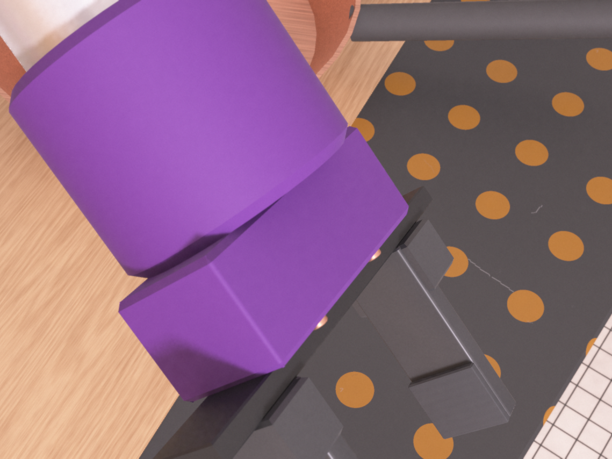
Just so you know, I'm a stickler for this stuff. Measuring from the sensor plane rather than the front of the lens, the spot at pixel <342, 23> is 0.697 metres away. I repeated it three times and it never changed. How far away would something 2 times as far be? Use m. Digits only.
1.394
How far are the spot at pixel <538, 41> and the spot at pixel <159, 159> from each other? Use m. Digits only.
0.564
